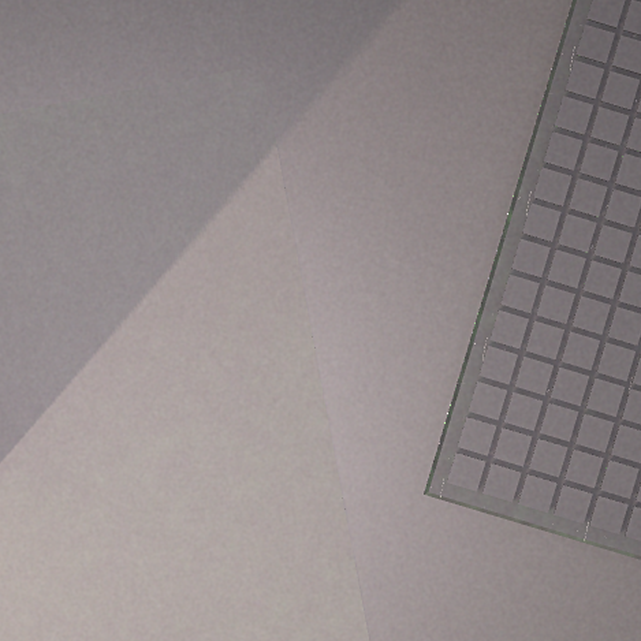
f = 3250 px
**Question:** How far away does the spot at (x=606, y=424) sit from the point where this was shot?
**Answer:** 165 centimetres

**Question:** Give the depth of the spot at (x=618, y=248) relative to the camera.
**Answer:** 165 centimetres

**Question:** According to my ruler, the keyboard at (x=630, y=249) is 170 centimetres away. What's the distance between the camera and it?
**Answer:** 170 centimetres

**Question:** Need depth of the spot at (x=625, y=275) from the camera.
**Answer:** 170 centimetres

